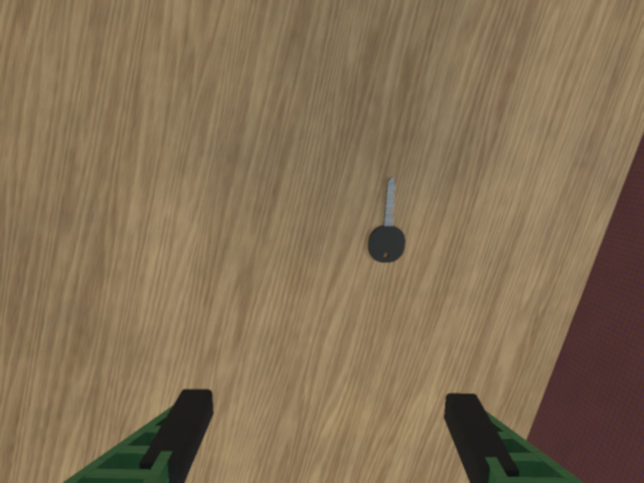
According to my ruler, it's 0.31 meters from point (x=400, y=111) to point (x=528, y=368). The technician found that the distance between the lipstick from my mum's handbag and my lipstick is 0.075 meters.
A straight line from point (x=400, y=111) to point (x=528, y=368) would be 0.31 meters long.
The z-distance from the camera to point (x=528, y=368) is 0.471 meters.
